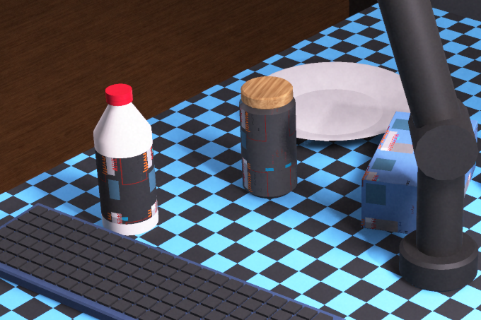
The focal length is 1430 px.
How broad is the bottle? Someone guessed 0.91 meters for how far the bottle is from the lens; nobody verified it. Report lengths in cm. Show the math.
Depth ≈ 161.5 cm
Opposite edges: (96, 162), (152, 157)
Span in pixels = √((152 − 96)² + (162 − 157)²) = 56 px
True span = depth × span in pixels ÷ focal length = 161.5 × 56 ÷ 1430 = 6.3 cm
